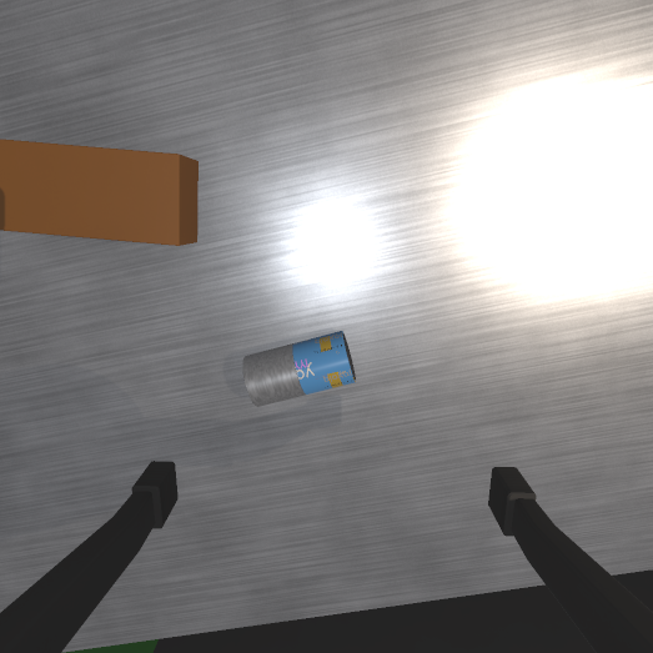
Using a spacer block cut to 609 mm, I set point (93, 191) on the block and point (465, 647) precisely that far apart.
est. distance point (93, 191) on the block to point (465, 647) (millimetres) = 609
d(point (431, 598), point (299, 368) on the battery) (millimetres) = 151
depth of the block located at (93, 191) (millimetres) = 170
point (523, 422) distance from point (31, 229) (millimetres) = 223
